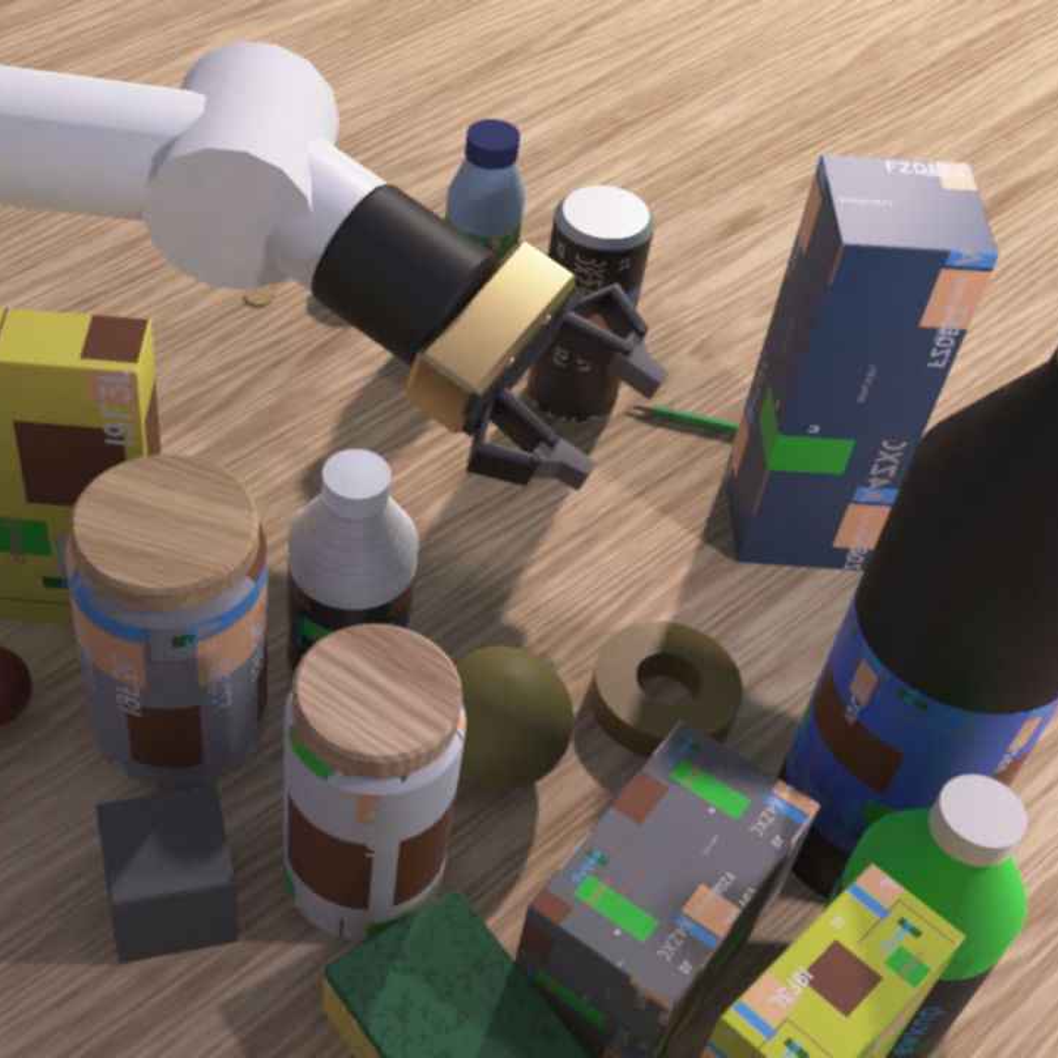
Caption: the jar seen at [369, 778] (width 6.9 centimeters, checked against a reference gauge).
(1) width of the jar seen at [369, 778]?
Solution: 6.9 centimeters
